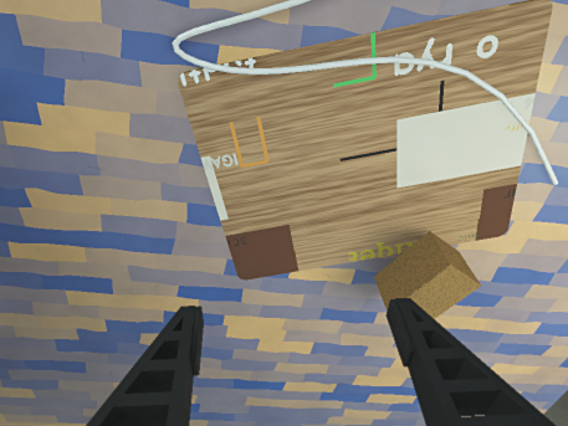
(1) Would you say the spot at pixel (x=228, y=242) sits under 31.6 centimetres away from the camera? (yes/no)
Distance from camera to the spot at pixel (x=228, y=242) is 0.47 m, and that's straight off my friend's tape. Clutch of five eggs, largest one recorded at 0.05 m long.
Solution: No
